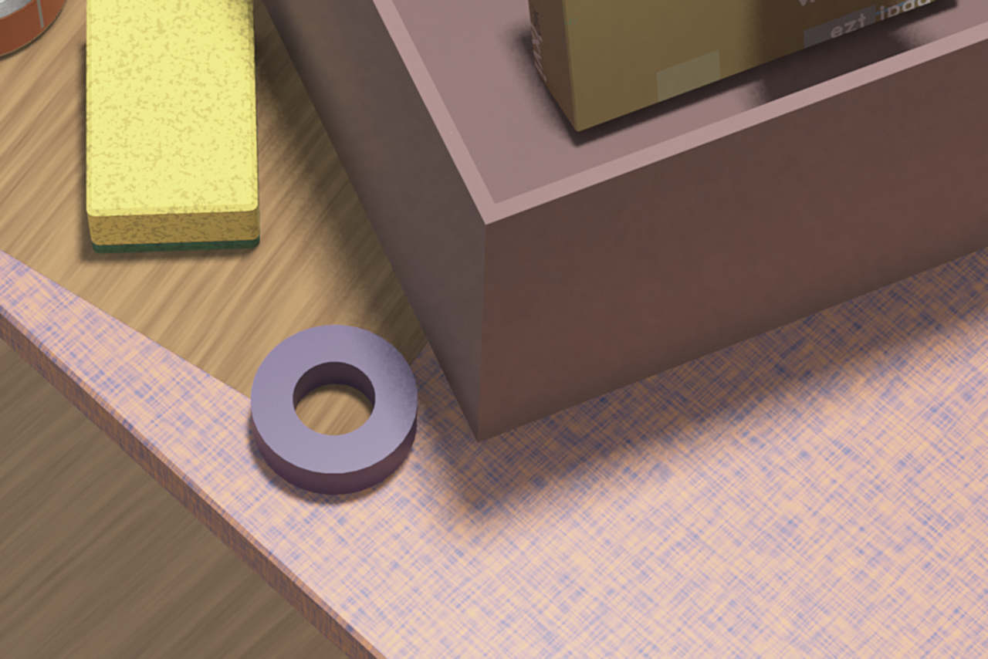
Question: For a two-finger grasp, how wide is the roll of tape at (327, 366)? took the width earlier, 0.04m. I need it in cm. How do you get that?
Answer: Actual size = 4.0 cm (given)
No estimate is needed, so the answer is 4.0 cm.
